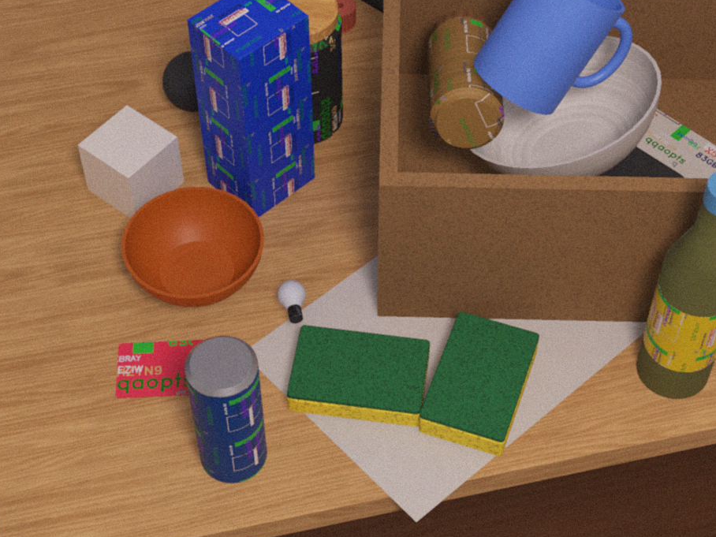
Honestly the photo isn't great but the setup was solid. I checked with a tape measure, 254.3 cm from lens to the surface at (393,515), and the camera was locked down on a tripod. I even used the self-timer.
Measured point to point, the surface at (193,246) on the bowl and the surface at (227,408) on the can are 35.9 cm apart.
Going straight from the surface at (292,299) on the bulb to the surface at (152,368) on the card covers 17.6 cm.
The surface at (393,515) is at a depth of 254.3 cm.
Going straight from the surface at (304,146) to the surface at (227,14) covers 21.7 cm.
